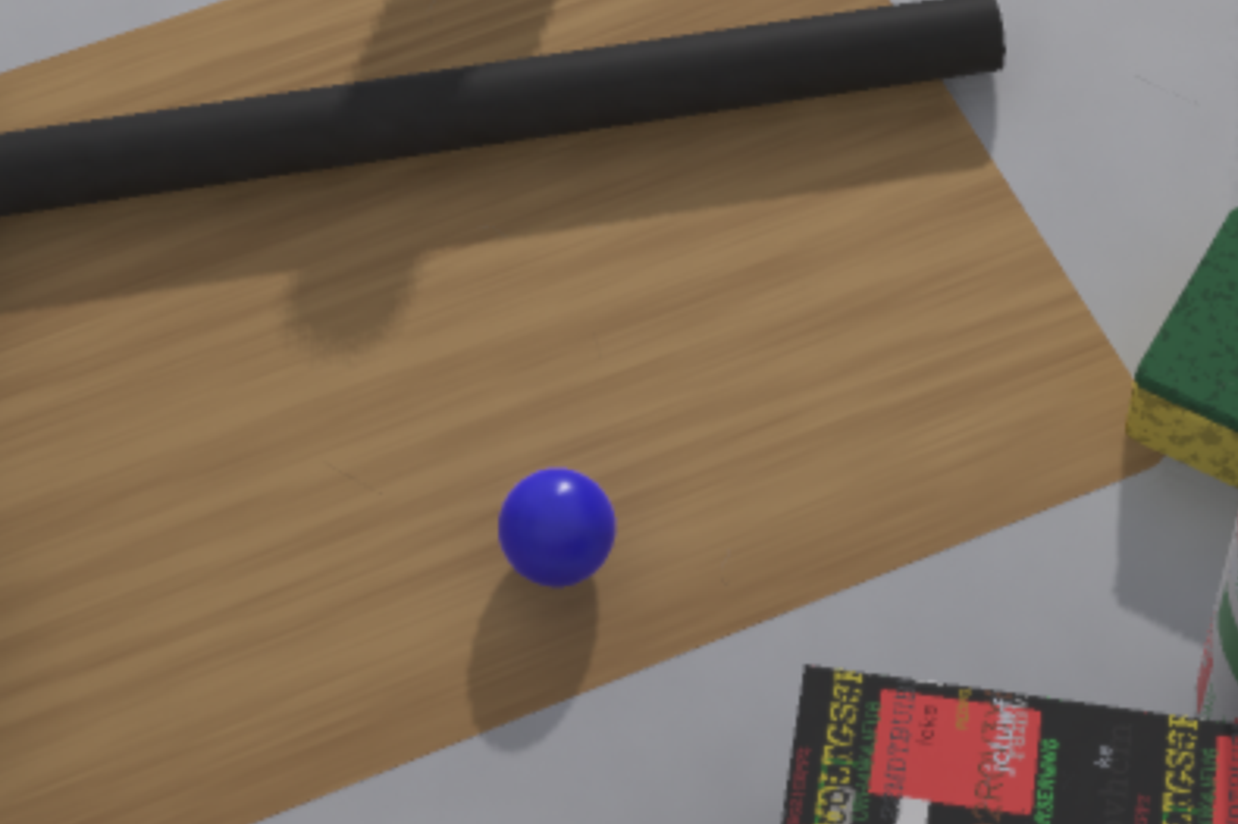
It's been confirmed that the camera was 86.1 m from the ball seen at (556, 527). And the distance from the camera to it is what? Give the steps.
86.1 m can't be right, so I'll go by the picture.
Real size: about 3.0 cm
Opposite edges: (499, 526), (612, 526)
Size in pixels = 612 - 499 = 113 px
Focal length: about 3240 px
Depth = focal length * real size / size in pixels = 3240 * 3.0 / 113 = 86.0 cm
